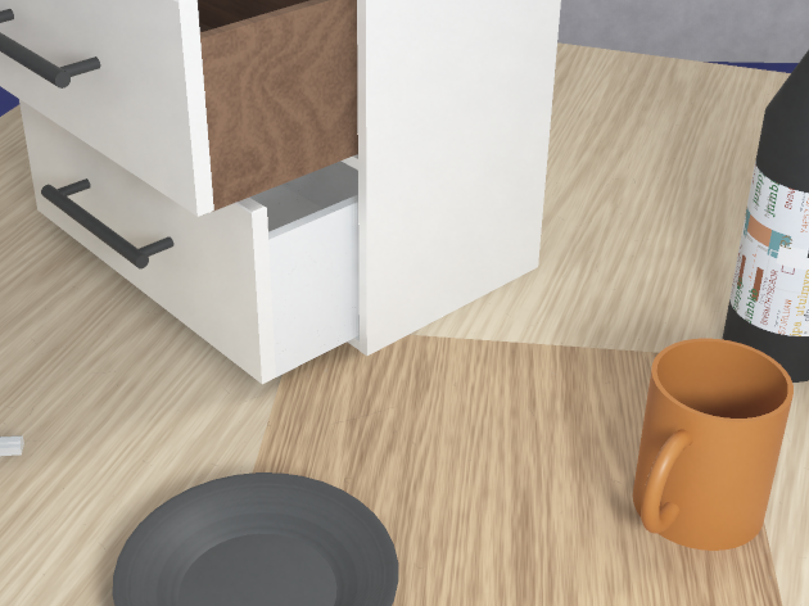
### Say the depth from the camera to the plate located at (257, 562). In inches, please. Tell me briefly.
Approximately 27.3 in.

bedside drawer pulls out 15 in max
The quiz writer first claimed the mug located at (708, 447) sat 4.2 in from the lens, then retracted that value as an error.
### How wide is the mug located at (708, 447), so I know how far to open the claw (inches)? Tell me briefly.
roughly 3 in

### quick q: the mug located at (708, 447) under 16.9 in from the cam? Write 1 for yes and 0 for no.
0

